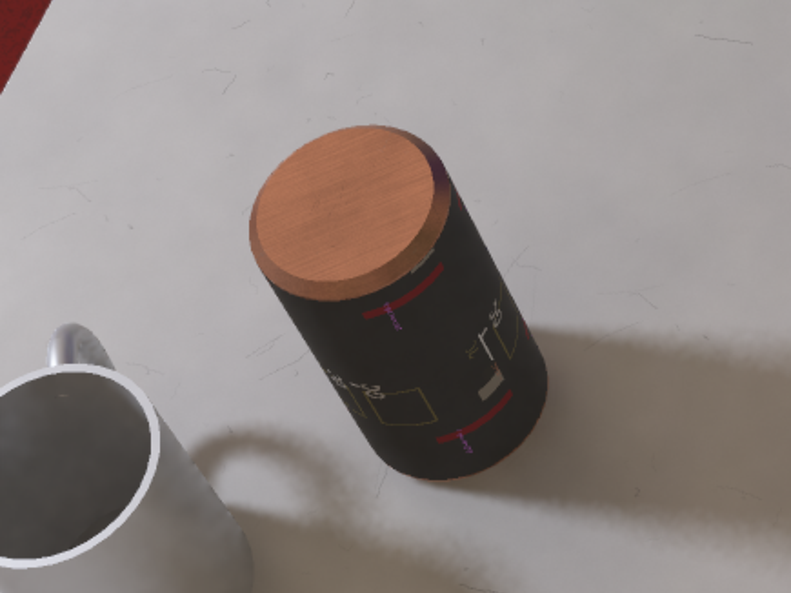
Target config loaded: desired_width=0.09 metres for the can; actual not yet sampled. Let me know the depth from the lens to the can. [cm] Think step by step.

Actual size ~ 6.3 cm
Edge pixels: (311, 350), (489, 258)
Apparent size = sqrt((489 - 311)**2 + (350 - 258)**2) = 200 px
Focal length ~ 3340 px
Depth = focal length * actual size / apparent size = 3340 * 6.3 / 200 = 105.2 cm
